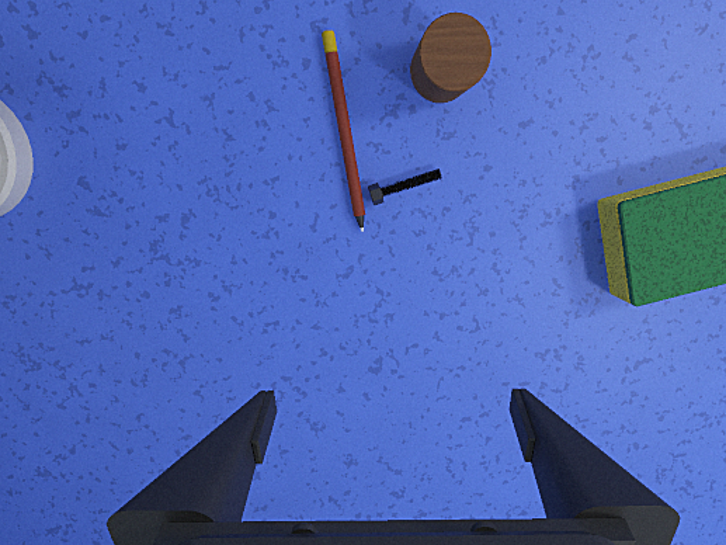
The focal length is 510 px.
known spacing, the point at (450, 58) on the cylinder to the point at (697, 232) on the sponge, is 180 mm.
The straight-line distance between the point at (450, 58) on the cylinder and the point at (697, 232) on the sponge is 180 mm.
